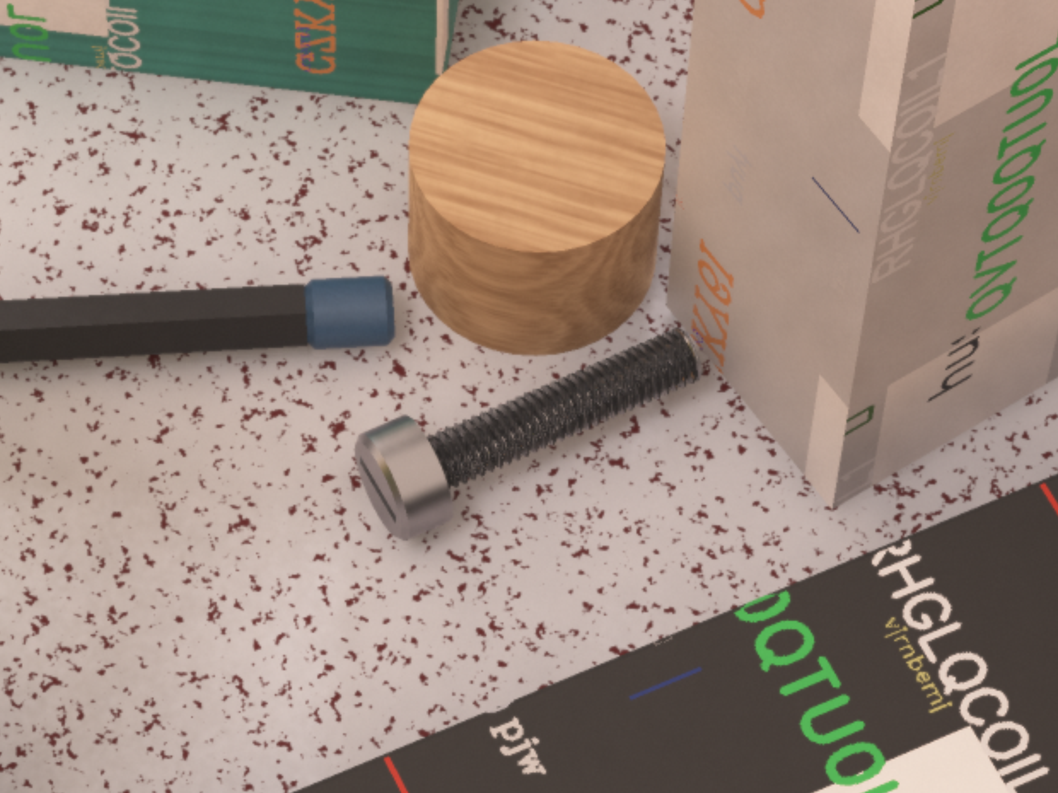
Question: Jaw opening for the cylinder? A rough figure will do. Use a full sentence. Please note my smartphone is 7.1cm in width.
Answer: The width of the cylinder is 3cm.

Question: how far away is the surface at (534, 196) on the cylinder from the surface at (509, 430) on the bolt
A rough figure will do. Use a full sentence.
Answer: The vector from the surface at (509, 430) on the bolt to the surface at (534, 196) on the cylinder has a length of 3cm.

